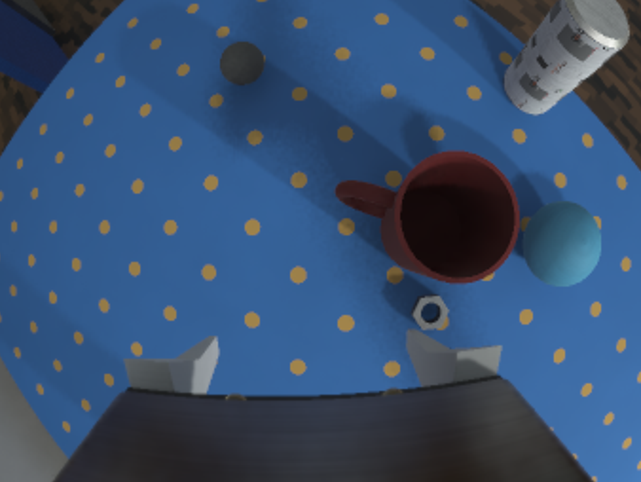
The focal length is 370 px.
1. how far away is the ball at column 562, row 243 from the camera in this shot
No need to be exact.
About 22cm.
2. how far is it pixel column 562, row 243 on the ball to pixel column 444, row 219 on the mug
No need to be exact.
About 10cm.
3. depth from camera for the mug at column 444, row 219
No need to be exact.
About 29cm.
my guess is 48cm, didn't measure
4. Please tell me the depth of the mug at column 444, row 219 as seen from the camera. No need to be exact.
About 29cm.
